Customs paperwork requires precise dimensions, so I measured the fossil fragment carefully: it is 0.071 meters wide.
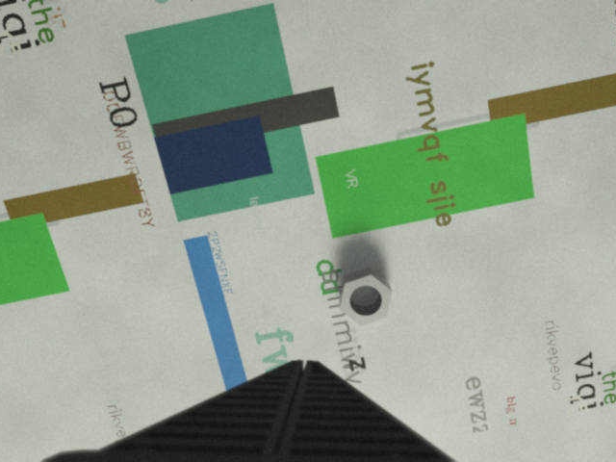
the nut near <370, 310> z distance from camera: 0.199 meters
